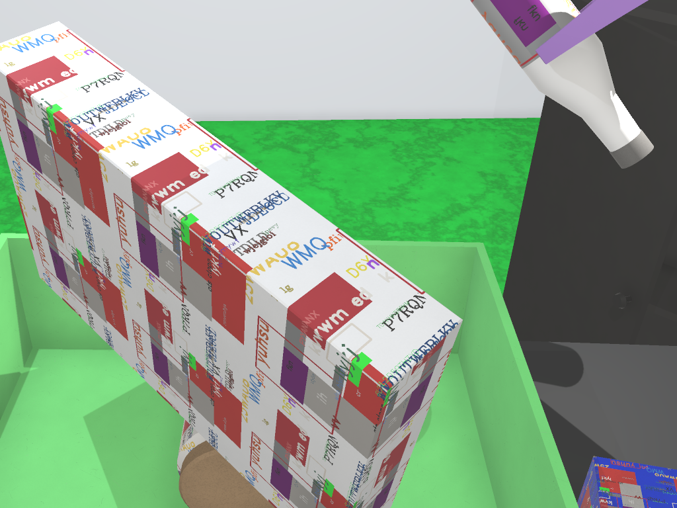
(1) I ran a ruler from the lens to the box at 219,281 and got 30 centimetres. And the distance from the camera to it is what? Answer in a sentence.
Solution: That's 30 centimetres.
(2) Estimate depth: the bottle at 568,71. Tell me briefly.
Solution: 50 centimetres from the camera.
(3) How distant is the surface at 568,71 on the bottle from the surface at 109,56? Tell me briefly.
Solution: Straight line: 201 centimetres.
